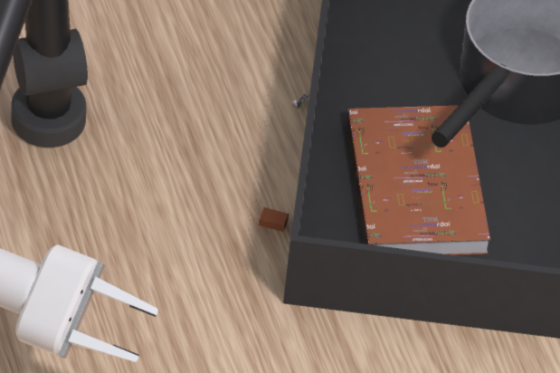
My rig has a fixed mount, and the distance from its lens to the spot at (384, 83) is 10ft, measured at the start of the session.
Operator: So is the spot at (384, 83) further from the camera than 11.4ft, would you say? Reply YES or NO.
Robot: NO
